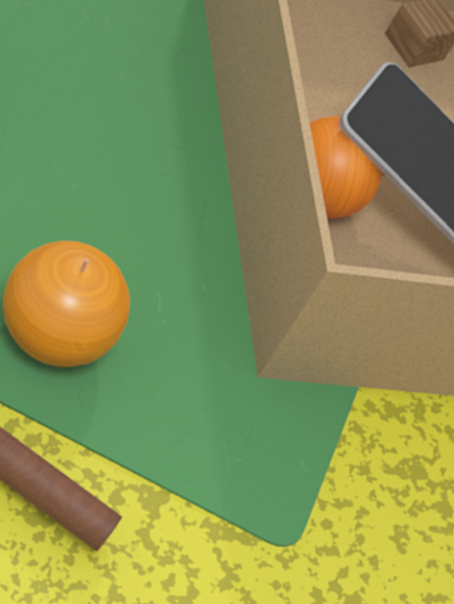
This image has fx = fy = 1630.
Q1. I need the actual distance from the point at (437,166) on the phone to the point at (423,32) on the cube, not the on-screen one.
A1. About 172 millimeters

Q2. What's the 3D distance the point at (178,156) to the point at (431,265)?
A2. About 196 millimeters

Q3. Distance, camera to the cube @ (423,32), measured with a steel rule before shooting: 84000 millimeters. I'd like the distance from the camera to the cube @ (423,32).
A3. I think there's been a mix-up: it looks like 1252 millimeters, not 84000 millimeters.

